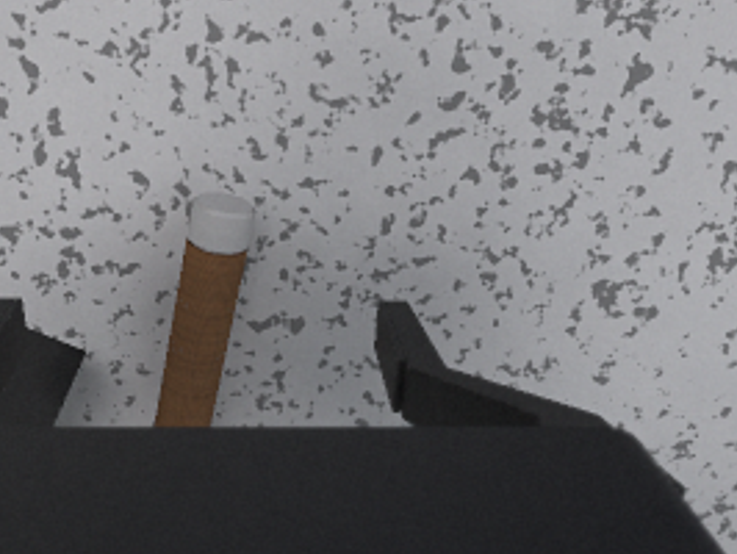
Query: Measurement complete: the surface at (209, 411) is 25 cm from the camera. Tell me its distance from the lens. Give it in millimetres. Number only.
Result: 250
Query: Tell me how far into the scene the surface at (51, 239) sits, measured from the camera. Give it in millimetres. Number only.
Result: 232
